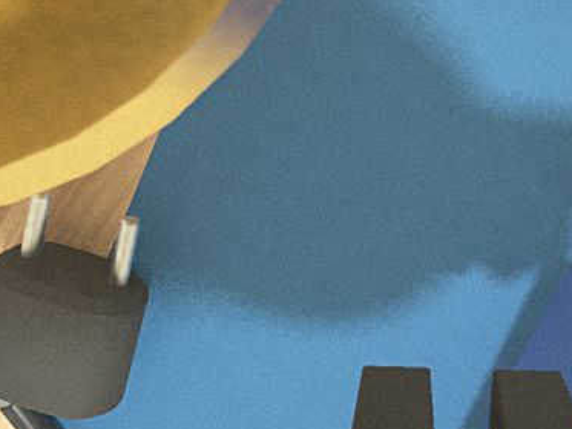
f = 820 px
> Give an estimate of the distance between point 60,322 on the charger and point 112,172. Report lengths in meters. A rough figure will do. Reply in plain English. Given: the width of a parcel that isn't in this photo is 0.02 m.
They're about 0.03 m apart.
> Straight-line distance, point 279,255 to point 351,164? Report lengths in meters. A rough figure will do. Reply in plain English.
The distance is about 0.03 m.
